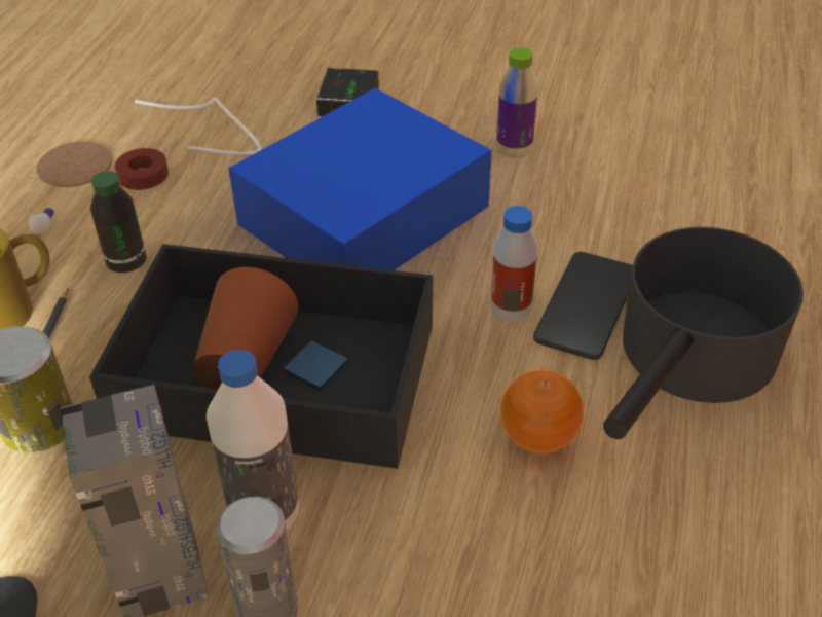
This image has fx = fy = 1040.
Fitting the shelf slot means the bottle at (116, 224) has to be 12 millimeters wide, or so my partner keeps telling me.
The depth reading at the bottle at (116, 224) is 1168 millimeters.
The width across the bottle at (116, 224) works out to 48 millimeters.
